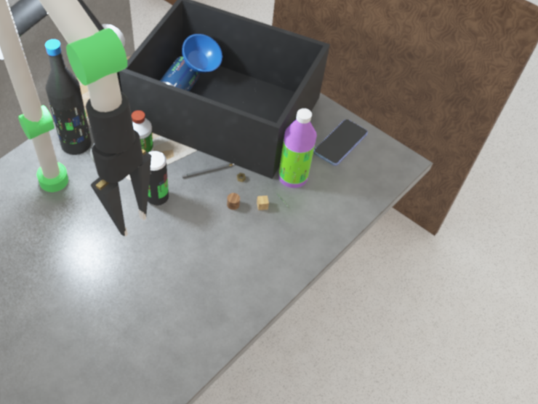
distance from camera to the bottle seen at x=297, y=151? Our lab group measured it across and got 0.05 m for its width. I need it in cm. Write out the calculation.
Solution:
Physical size ≈ 5.0 cm (given)
Edge pixels: (283, 145), (312, 151)
Size in pixels = sqrt((312 - 283)^2 + (151 - 145)^2) = 30 px
Focal length ≈ 660 px
Depth = focal length * physical size / size in pixels = 660 * 5.0 / 30 = 110.0 cm
